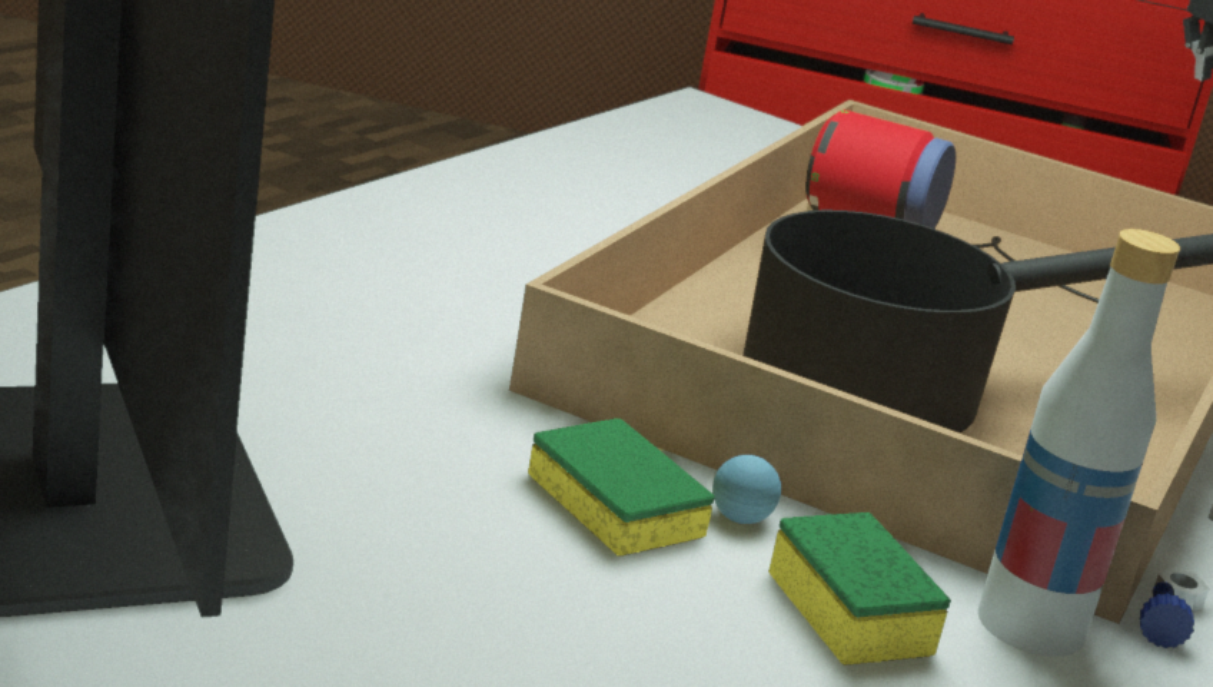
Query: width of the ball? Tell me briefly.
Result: Around 0.038m, I'd say.
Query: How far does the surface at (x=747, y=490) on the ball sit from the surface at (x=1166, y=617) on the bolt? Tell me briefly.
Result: Just about 0.24m.
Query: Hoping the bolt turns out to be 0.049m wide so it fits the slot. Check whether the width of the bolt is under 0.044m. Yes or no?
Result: Yes
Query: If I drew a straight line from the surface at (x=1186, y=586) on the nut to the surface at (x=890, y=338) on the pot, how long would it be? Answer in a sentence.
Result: They're about 0.232m apart.
